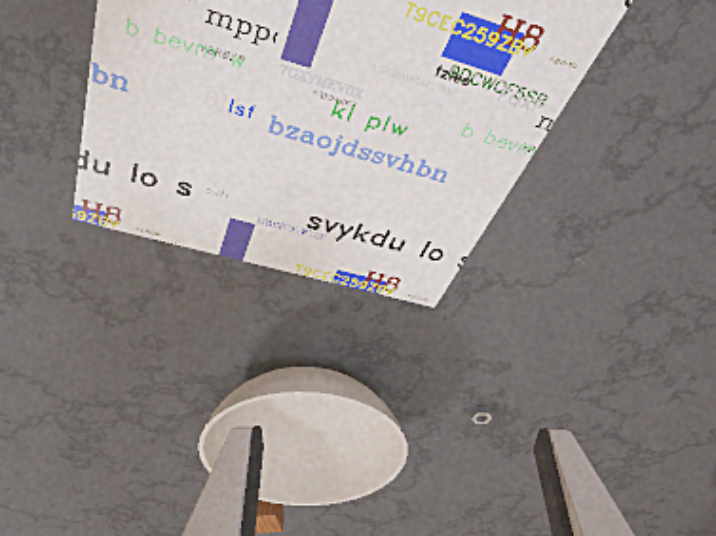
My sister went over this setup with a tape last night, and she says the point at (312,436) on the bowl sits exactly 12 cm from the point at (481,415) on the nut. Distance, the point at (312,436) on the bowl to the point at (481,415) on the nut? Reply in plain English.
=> Straight line: 12 cm.
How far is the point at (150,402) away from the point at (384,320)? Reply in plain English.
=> Straight line: 17.8 cm.
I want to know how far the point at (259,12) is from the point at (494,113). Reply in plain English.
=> I get 11.7 cm.
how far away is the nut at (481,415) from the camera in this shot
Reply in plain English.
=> 50.2 cm from the camera.
